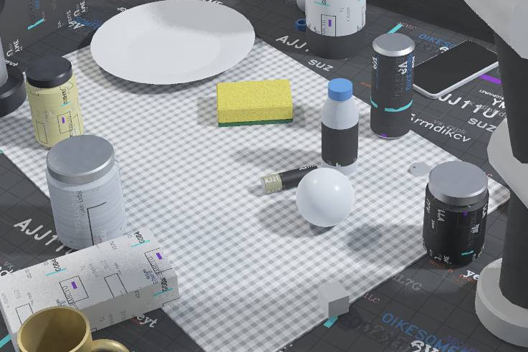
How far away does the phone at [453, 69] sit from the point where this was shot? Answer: Approx. 146.3 centimetres.
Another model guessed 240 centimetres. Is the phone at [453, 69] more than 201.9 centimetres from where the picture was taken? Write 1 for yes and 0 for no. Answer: 0
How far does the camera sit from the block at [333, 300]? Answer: Approx. 106.9 centimetres.
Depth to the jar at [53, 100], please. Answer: Approx. 130.3 centimetres.
